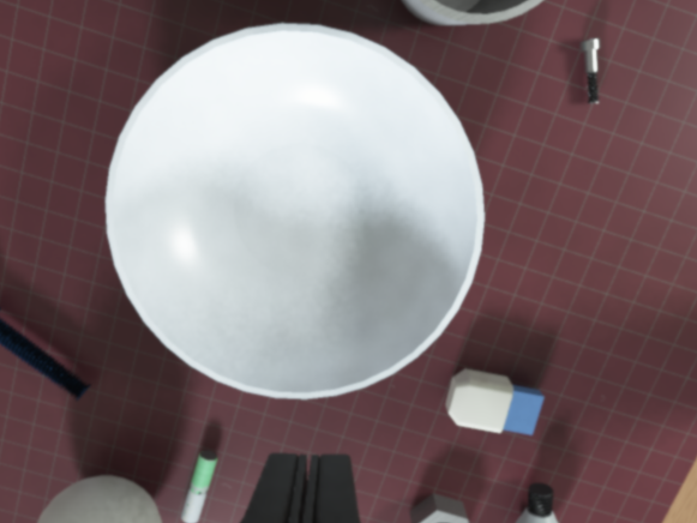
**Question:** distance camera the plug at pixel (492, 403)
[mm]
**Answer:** about 336 mm

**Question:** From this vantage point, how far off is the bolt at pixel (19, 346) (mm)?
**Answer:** about 334 mm

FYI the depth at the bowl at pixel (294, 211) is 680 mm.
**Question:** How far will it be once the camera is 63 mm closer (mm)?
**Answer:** 617 mm

